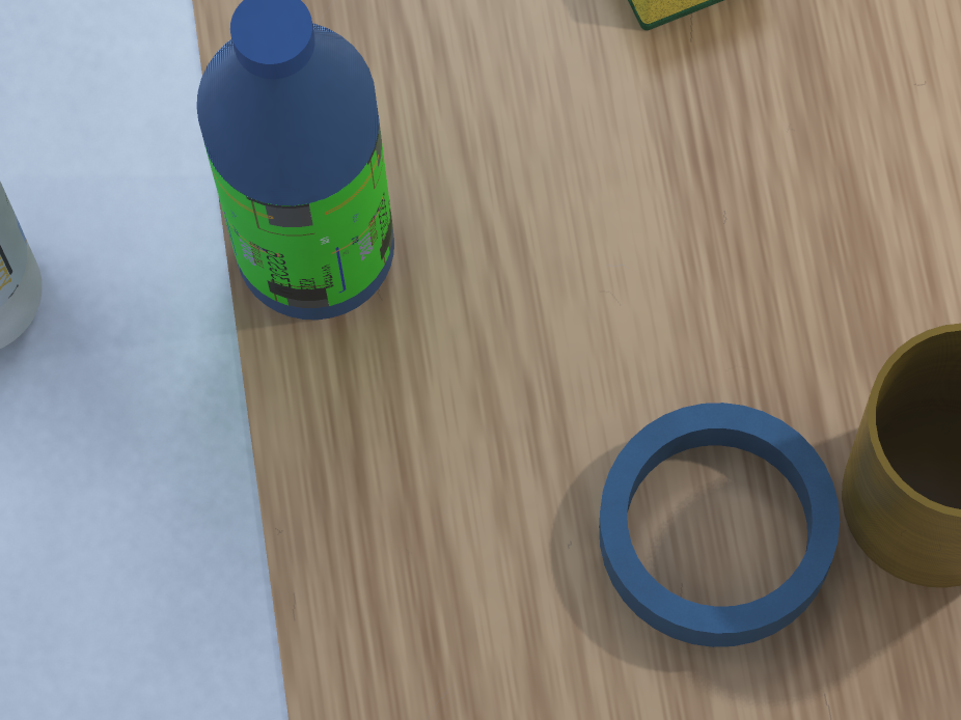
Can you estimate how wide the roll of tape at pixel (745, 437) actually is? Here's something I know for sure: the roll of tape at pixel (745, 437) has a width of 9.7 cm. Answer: 9.7 cm
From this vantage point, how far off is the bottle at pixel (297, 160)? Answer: 110.6 cm
